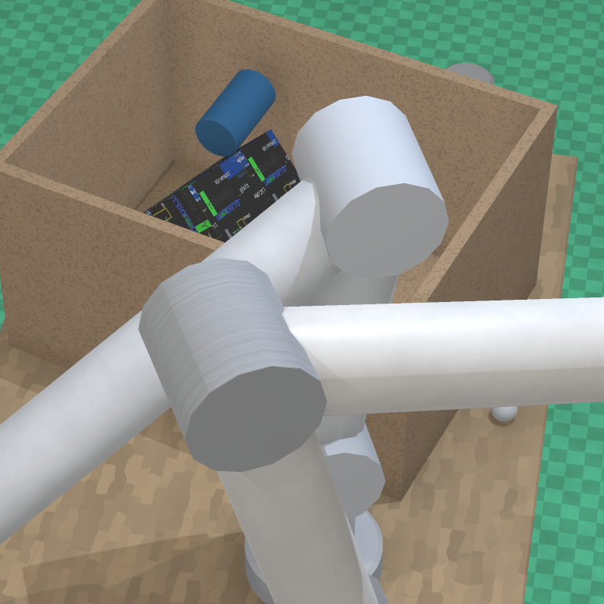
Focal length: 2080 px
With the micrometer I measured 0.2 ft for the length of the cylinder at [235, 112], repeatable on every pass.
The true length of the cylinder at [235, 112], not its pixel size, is 0.2 ft.
